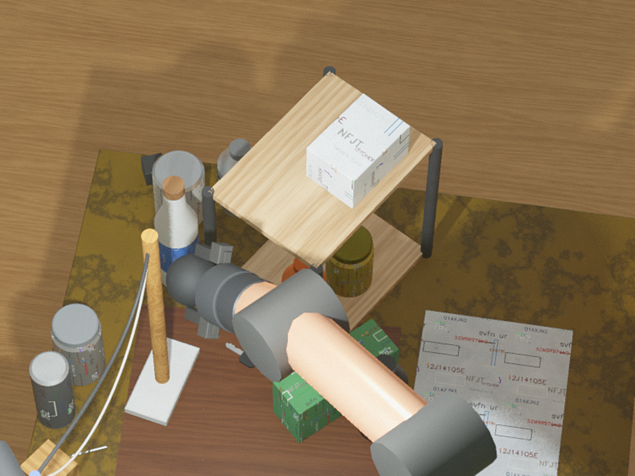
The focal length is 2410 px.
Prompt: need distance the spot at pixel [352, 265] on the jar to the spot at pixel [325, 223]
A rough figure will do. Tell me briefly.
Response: Roughly 0.2 metres.

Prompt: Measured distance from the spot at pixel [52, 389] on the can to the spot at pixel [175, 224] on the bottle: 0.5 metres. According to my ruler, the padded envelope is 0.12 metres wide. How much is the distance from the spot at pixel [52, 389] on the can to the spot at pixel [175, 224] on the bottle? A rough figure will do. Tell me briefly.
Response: It's 0.5 metres, as stated.

